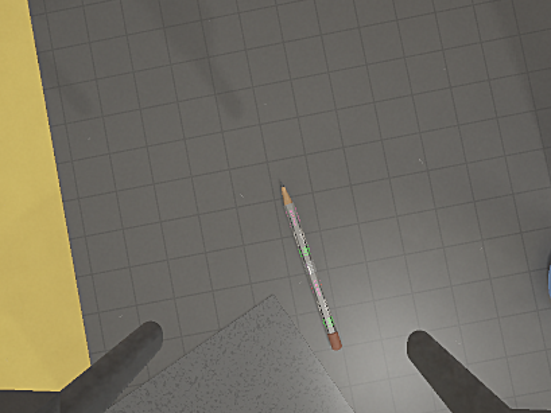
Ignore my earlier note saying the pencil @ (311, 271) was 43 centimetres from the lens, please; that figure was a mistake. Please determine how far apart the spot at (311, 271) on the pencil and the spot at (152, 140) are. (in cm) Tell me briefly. I get 17.8 centimeters.
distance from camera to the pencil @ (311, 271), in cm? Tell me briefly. About 32.4 centimeters.
